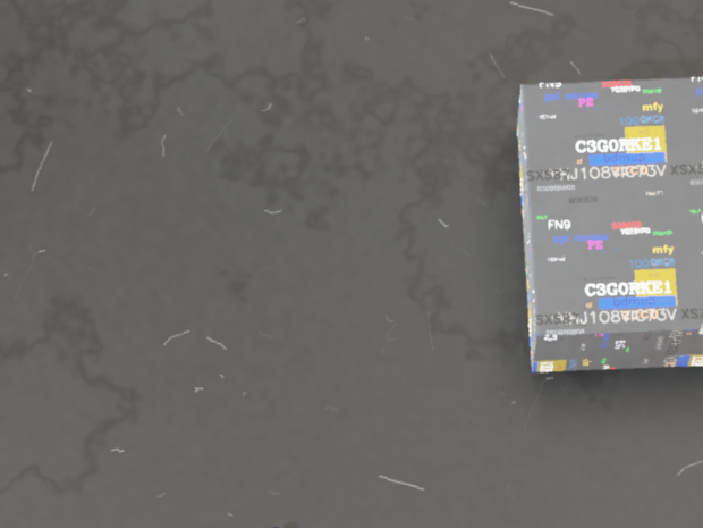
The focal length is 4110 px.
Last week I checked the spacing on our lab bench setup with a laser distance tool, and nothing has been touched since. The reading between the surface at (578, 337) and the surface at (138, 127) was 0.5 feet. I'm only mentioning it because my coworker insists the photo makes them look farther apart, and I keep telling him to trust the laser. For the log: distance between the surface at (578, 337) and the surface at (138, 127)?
0.5 feet
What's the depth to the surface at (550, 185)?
3.9 feet
